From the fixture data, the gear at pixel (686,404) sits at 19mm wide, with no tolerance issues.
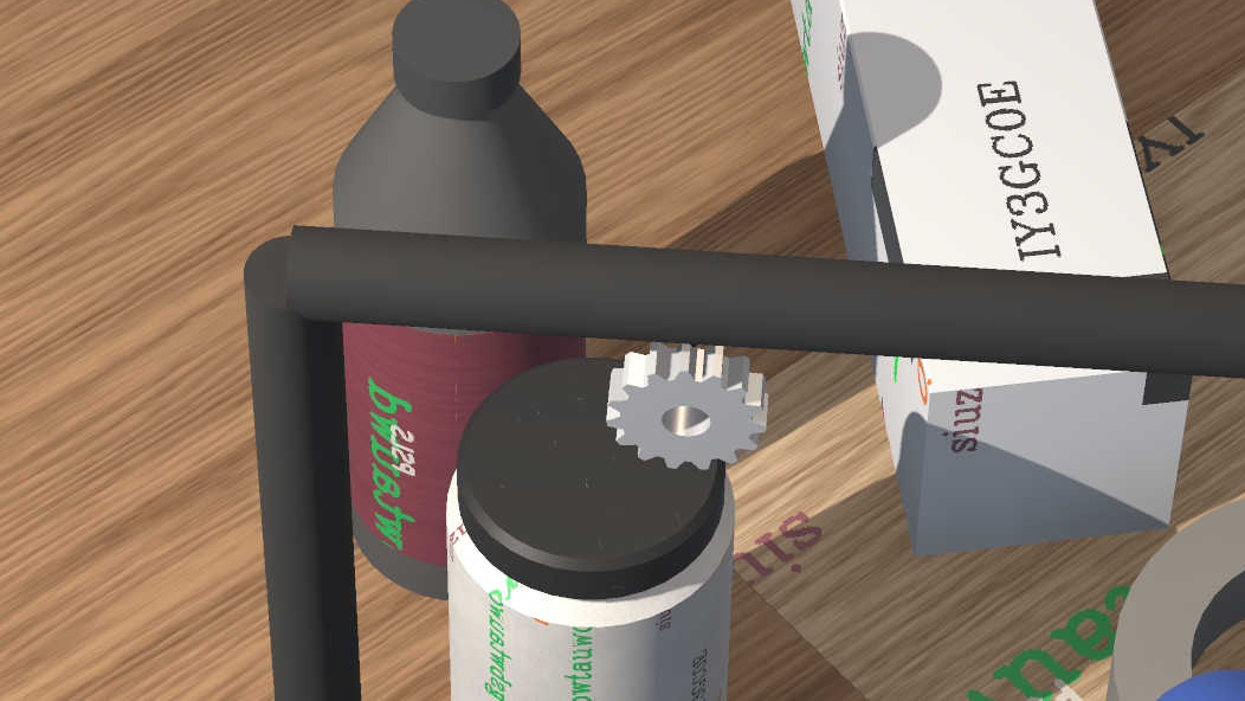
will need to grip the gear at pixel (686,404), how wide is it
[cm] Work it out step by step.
True size = 1.9 cm, as given
There's nothing to calculate: the width is 1.9 cm.
